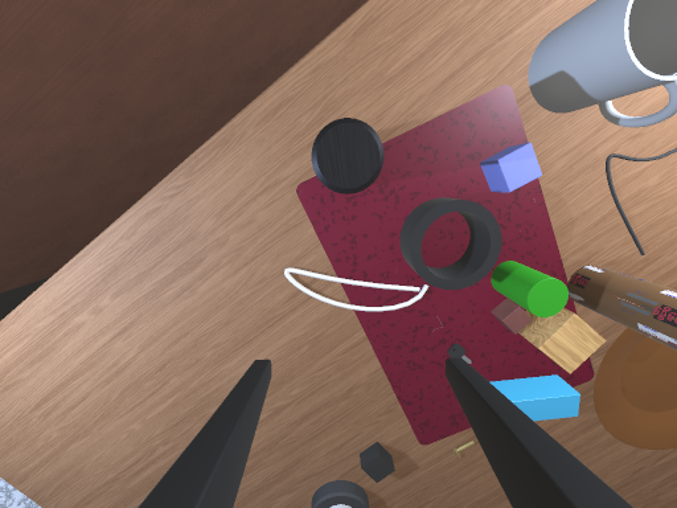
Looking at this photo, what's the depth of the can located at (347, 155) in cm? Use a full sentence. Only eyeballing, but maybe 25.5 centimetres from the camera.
The distance from the camera to the can located at (347, 155) is 20.8 centimetres.
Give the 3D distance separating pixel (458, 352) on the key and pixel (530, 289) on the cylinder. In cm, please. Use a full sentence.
The direct distance between pixel (458, 352) on the key and pixel (530, 289) on the cylinder works out to 13.9 centimetres.
